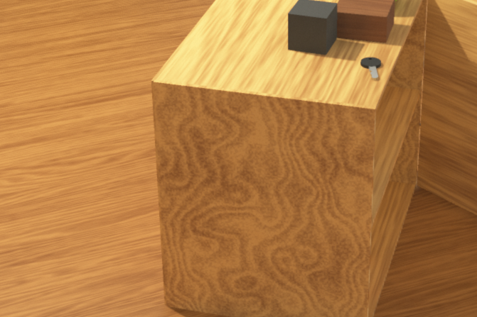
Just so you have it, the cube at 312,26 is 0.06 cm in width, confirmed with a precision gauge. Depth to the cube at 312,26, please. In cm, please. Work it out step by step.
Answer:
0.06 cm can't be right, so I'll go by the picture.
Real size: about 5.7 cm
Opposite edges: (288, 23), (336, 29)
Apparent size = sqrt((336 - 288)^2 + (29 - 23)^2) = 48 px
Focal length: about 1220 px
Depth = focal length * real size / apparent size = 1220 * 5.7 / 48 = 144.9 cm
